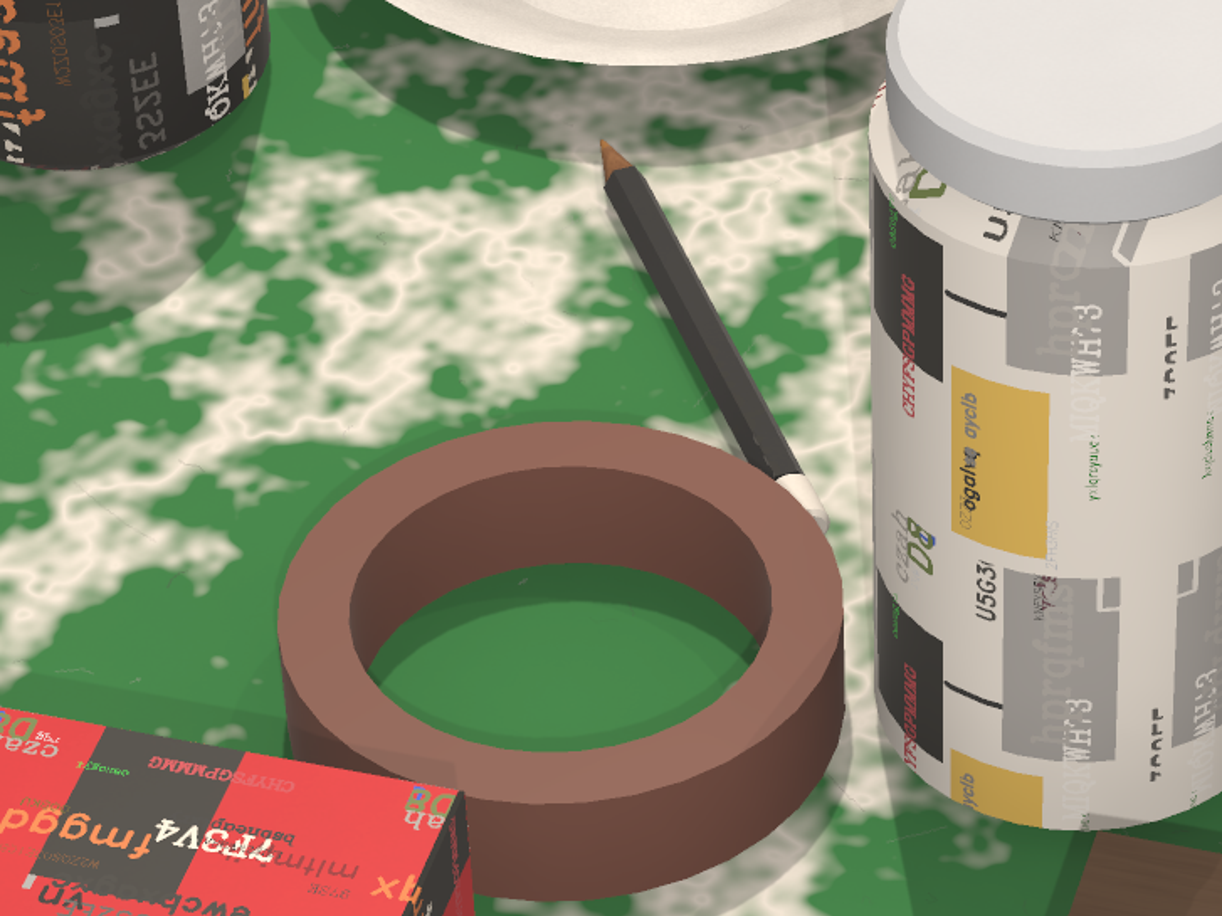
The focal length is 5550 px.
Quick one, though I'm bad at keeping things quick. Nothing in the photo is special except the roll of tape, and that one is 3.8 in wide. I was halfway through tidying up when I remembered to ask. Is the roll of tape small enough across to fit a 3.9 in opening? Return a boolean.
true

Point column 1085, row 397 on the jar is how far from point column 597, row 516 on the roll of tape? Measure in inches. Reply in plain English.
5.7 in

